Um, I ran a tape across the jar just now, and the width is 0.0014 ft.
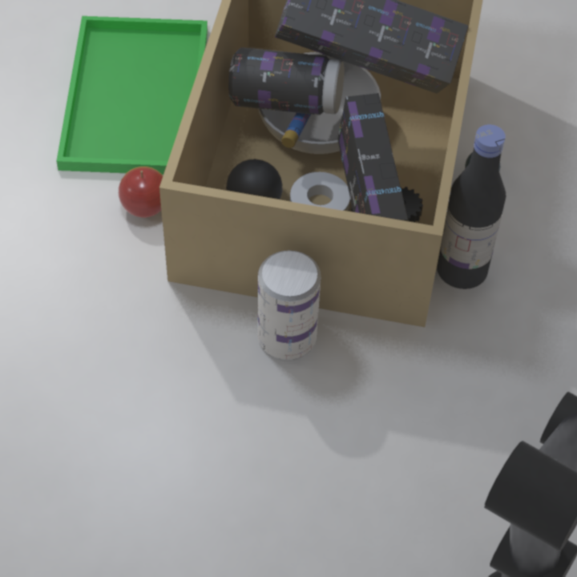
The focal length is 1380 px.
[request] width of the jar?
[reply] Roughly 0.2 ft. The 0.0014 ft figure must have the wrong number or unit.
